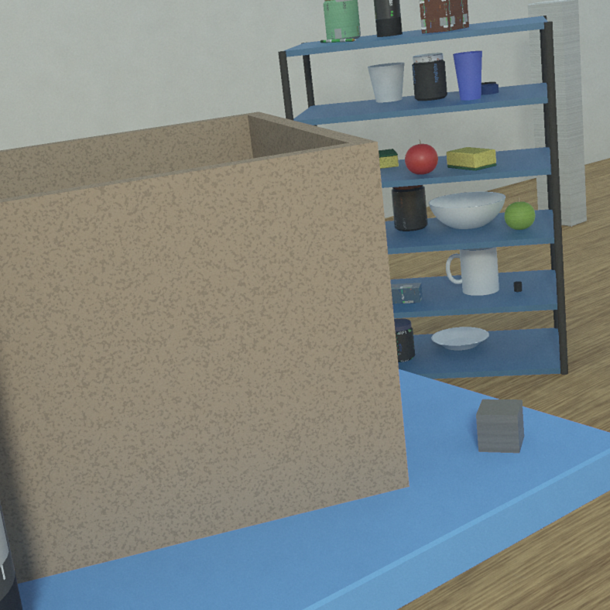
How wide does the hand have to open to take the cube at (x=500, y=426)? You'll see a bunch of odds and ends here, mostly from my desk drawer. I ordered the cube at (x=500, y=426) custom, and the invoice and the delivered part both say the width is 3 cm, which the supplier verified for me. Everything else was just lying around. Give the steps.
Actual size = 3.0 cm (as stated)
There's nothing to calculate: the width is 3.0 cm.
